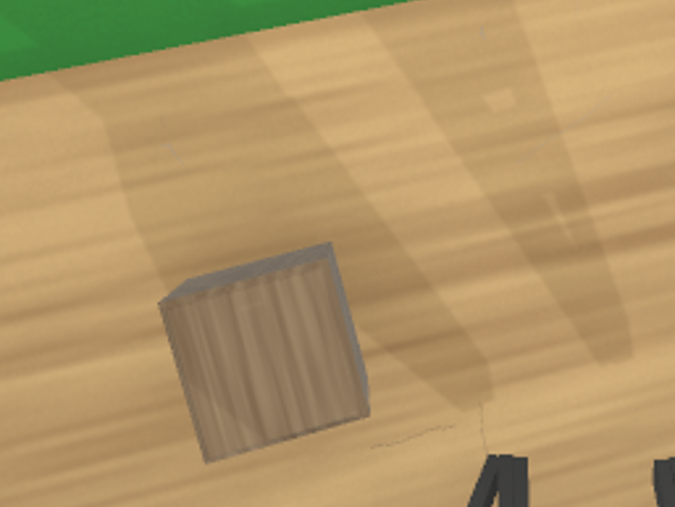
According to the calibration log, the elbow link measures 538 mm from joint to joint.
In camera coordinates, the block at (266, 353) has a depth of 113 mm.
